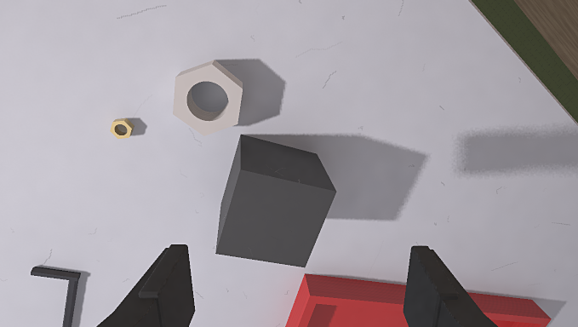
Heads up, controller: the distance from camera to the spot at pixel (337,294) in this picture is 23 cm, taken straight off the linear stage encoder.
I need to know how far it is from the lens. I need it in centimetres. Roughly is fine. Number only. 23
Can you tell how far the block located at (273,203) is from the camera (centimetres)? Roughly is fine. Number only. 16
